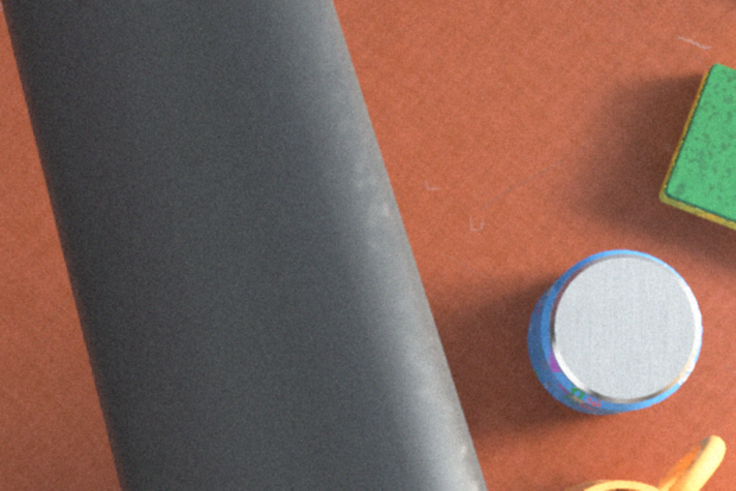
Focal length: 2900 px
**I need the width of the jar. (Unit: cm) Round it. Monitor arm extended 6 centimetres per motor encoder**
That'd be about 7 centimetres.

